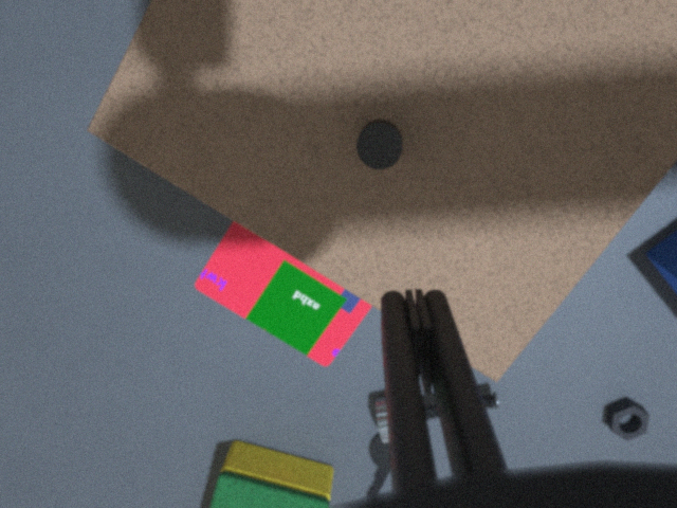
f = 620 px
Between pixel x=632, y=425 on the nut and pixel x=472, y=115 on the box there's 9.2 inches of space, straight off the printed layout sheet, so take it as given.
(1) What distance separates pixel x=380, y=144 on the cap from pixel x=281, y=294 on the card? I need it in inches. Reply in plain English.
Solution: 5.5 inches
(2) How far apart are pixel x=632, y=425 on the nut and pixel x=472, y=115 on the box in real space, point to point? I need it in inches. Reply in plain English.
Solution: You said it's 9.2 inches.
